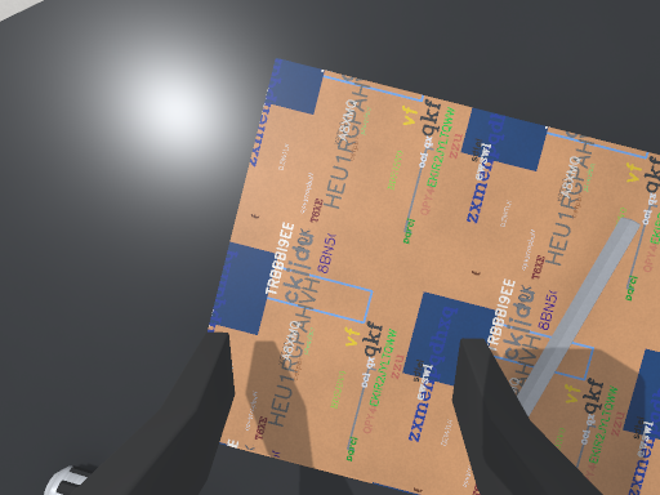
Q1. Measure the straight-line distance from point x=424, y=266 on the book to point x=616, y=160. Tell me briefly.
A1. Around 0.069m.

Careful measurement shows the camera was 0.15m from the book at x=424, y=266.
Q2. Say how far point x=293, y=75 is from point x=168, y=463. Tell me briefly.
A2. I get 0.115m.

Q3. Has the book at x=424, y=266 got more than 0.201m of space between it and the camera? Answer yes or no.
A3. No.

